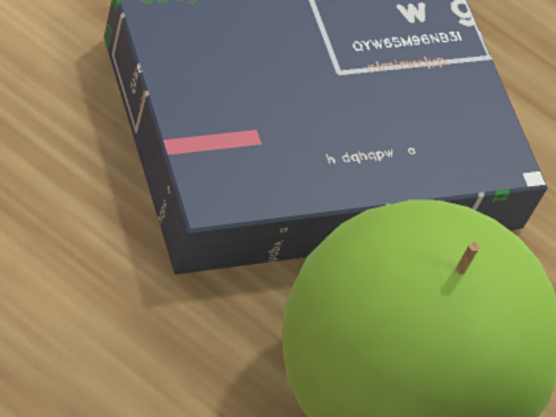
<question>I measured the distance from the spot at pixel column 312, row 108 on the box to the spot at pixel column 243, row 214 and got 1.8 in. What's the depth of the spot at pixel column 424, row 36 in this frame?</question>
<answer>It's 21.4 in away.</answer>
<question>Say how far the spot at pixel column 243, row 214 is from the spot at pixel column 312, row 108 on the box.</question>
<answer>Straight line: 1.8 in.</answer>
